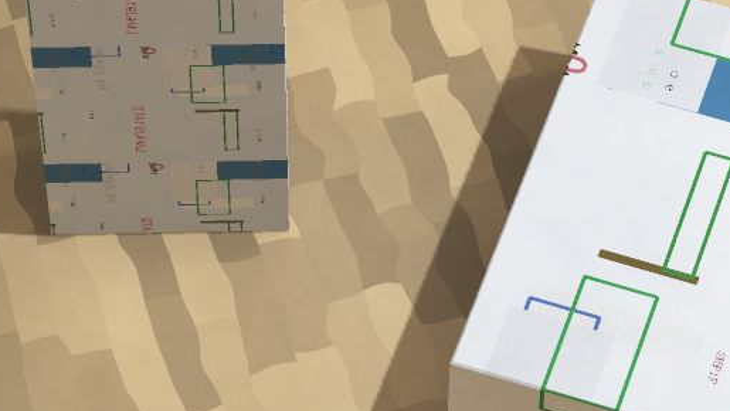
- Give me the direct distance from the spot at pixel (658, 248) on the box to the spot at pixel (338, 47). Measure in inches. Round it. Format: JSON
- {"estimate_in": 6}
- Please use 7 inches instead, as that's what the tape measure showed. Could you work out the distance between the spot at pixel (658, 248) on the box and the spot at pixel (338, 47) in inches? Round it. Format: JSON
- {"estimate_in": 7}
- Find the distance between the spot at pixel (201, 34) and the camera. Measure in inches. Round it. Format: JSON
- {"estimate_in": 49}
